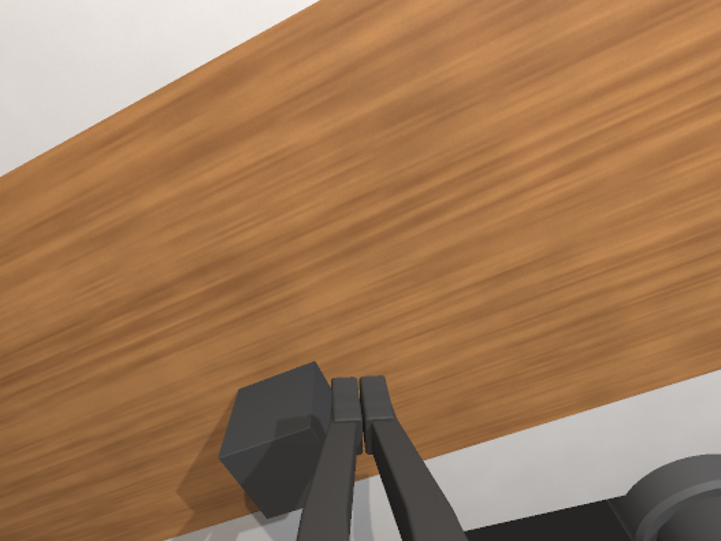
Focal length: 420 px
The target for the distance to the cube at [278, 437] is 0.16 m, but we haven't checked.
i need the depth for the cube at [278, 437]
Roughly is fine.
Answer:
0.19 m
